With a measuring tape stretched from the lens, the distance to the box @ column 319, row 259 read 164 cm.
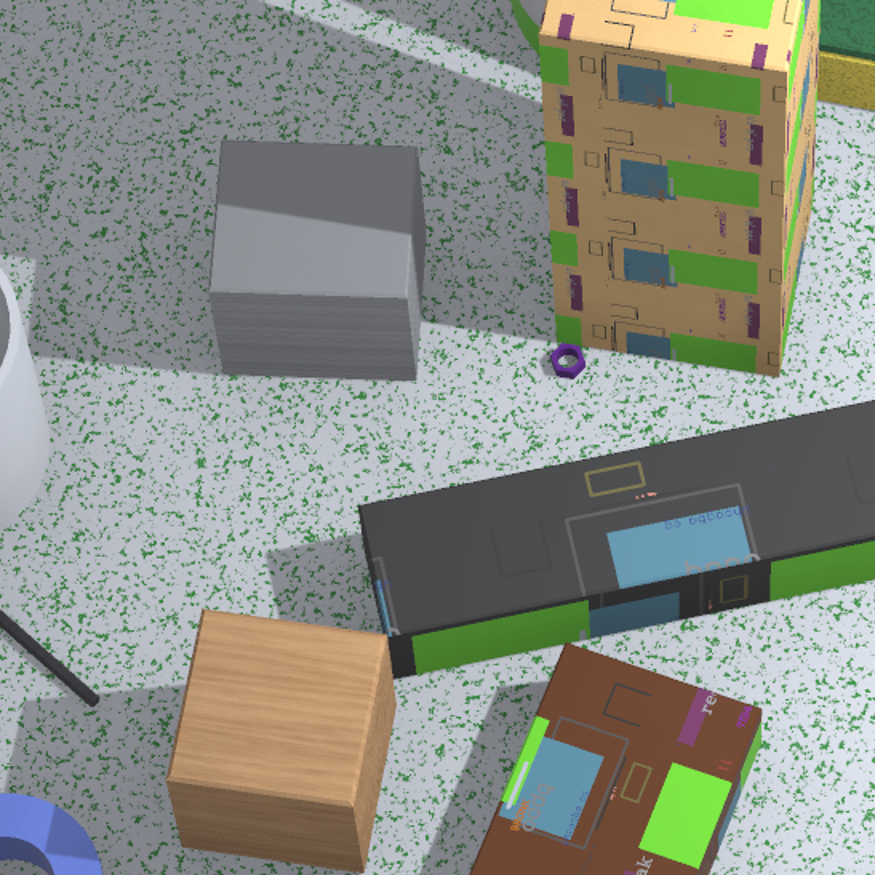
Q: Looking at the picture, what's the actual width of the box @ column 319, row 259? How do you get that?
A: Distance from the camera: about 164.0 cm (from the question)
Endpoints: (211, 256), (423, 264)
Apparent span = sqrt((423 - 211)^2 + (264 - 256)^2) = 212 px
Focal length: about 5360 px
Real span = distance from the camera * apparent span / focal length = 164.0 * 212 / 5360 = 6.5 cm
